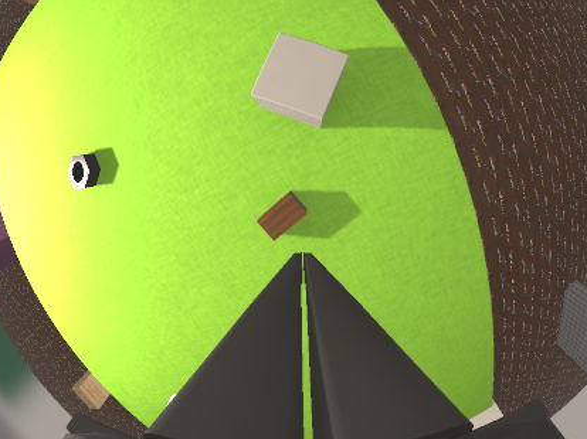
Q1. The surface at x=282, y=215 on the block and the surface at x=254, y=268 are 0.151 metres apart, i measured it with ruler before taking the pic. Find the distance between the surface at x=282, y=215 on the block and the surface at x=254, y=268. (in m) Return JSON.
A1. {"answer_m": 0.151}

